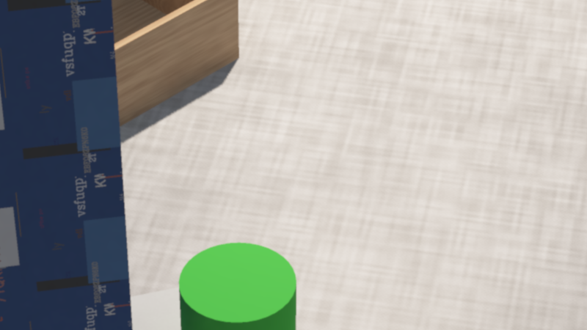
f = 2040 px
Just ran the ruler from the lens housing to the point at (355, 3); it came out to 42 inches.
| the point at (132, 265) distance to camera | 35.8 inches |
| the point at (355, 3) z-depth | 42 inches |
